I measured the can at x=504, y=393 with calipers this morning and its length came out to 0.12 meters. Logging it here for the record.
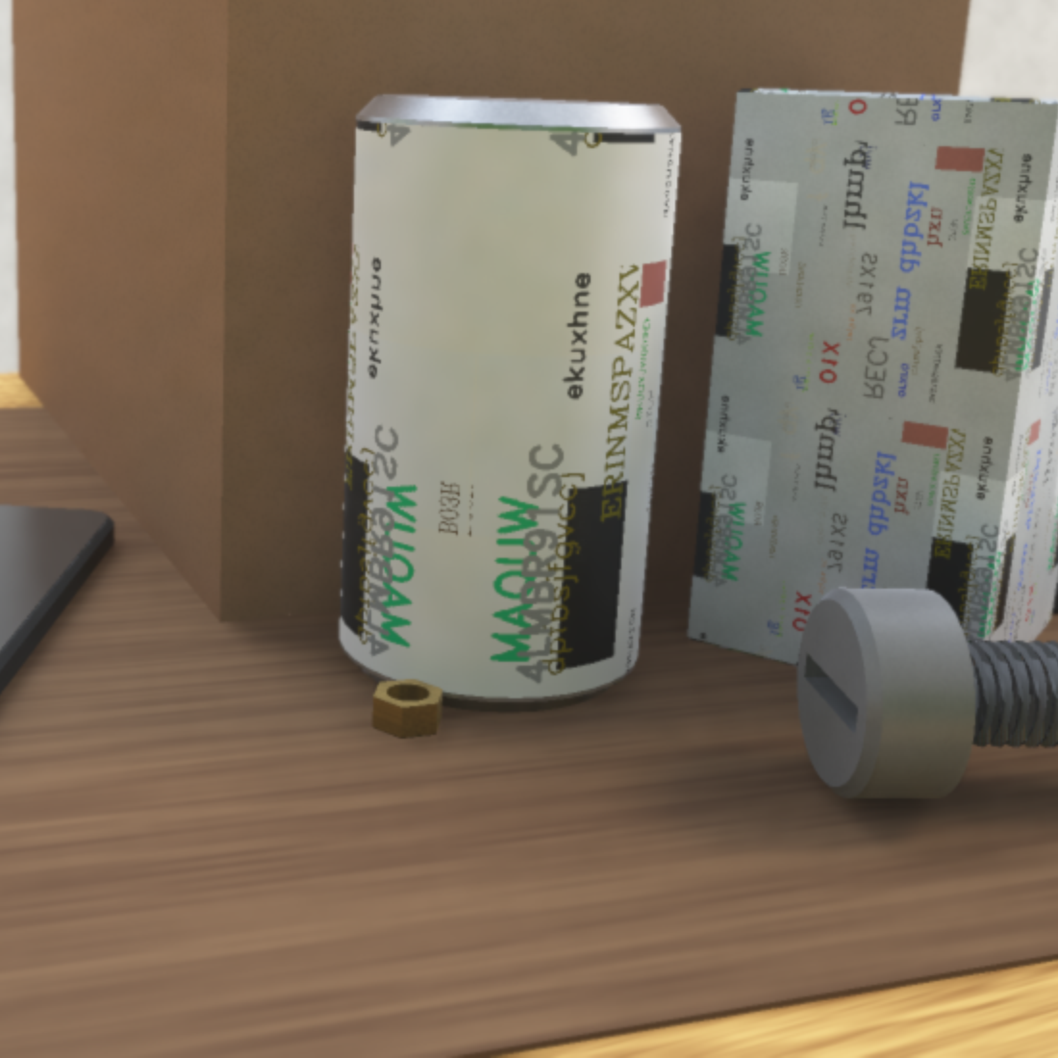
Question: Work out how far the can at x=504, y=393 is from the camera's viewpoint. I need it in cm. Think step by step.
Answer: Physical size = 12.0 cm (given)
Opposite edges: (496, 711), (519, 98)
Size in the image = √((519 - 496)² + (711 - 98)²) = 613 px
Focal length ≈ 1500 px
Distance from the camera = focal length × physical size / size in the image = 1500 × 12.0 / 613 = 29.4 cm
